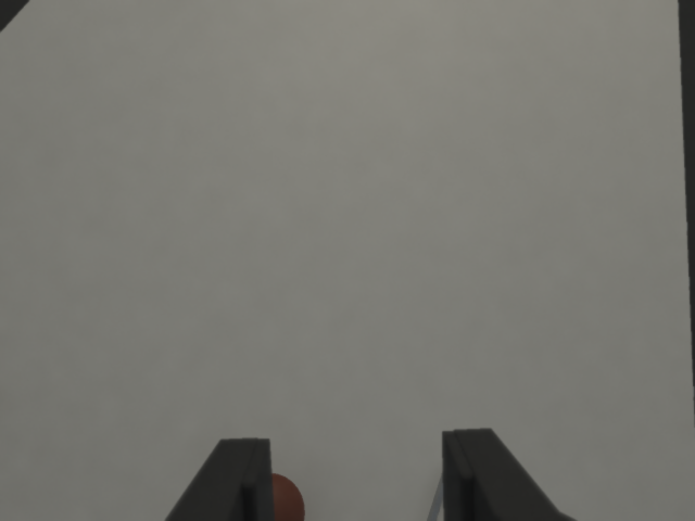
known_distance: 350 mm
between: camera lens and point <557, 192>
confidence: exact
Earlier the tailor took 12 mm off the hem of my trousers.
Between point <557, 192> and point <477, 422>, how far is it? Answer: 173 mm
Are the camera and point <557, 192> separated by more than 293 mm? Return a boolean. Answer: true
